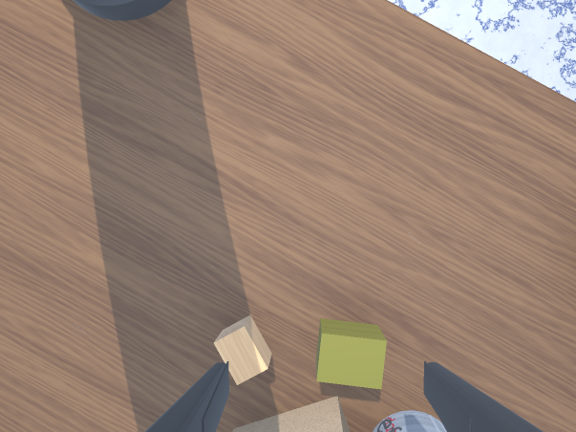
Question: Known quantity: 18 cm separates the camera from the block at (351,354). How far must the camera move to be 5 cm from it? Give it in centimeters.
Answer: 13

